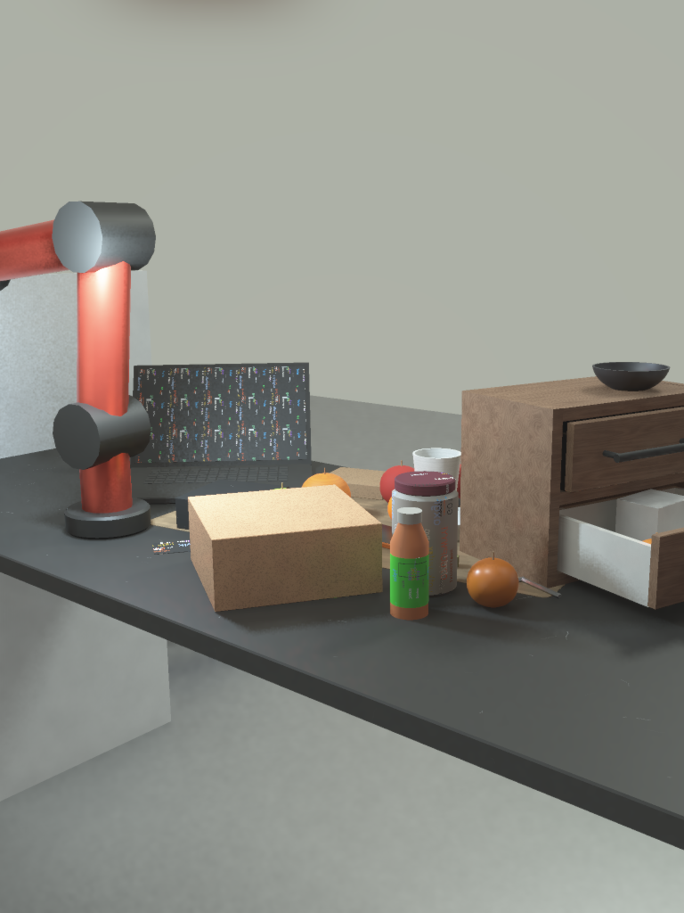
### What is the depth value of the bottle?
The camera sees the bottle at a depth of 44.8 inches.

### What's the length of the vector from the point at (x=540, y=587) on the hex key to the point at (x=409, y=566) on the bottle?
Straight-line distance, the point at (x=540, y=587) on the hex key to the point at (x=409, y=566) on the bottle: 8.1 inches.

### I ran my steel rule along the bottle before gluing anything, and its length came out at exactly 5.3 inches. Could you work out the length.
The overall length of the bottle works out to 5.3 inches.

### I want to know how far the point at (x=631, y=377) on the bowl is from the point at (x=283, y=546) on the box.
The segment joining the point at (x=631, y=377) on the bowl and the point at (x=283, y=546) on the box has a length of 20.8 inches.

